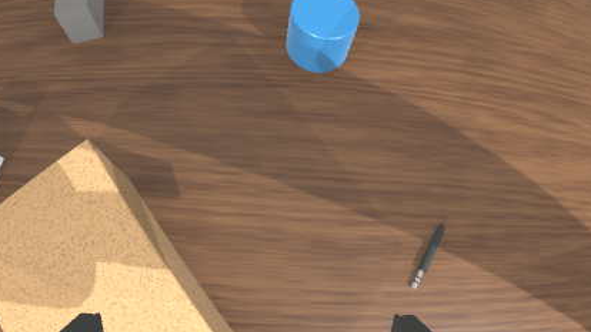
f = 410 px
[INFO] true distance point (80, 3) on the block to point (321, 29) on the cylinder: 18 centimetres.
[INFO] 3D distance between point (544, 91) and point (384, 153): 18.2 centimetres.
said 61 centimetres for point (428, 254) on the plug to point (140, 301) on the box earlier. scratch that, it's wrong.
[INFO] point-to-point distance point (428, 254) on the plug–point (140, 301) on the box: 19.1 centimetres.
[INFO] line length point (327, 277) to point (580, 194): 24.1 centimetres.
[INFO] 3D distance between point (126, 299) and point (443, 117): 26 centimetres.
